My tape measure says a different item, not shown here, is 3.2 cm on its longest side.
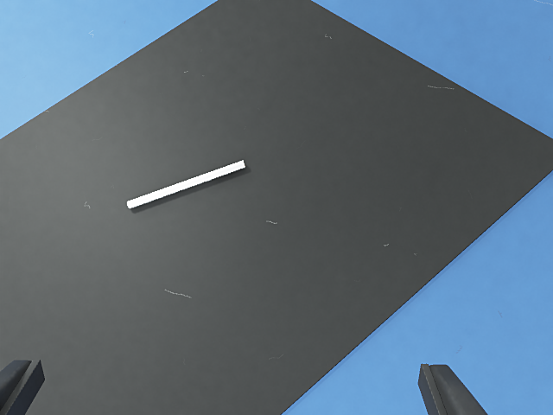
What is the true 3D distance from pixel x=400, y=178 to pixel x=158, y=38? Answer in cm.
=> 18.7
